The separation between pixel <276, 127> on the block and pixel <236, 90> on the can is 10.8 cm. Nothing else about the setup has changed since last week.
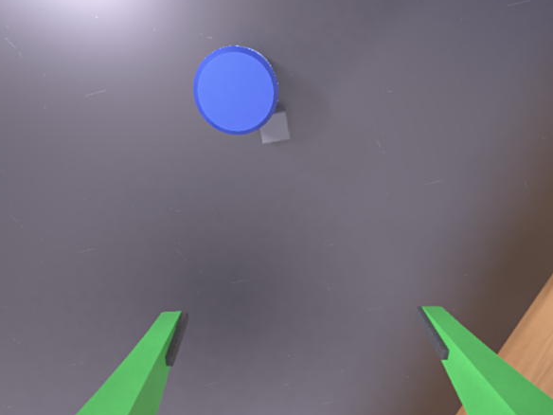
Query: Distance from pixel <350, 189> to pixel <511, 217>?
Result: 22.2 cm
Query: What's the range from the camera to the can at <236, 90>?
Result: 27.1 cm
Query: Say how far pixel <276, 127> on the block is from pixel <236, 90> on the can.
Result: 10.8 cm
